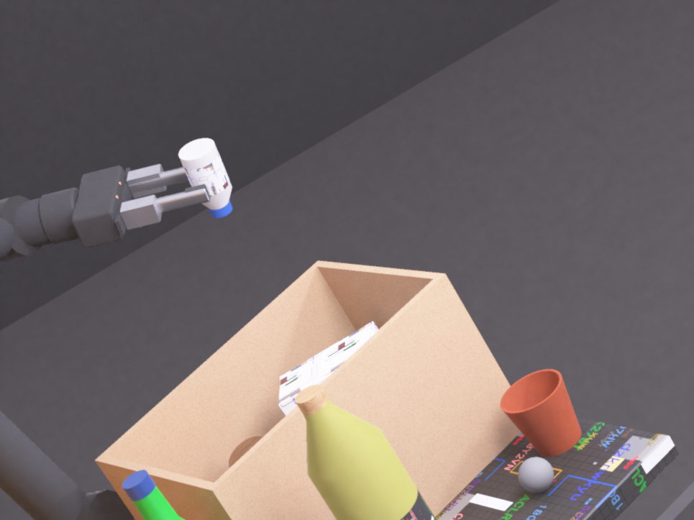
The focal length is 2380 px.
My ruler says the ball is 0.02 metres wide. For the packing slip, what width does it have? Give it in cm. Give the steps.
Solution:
Real span = 2.0 cm (your figure)
So the width is 2.0 cm.
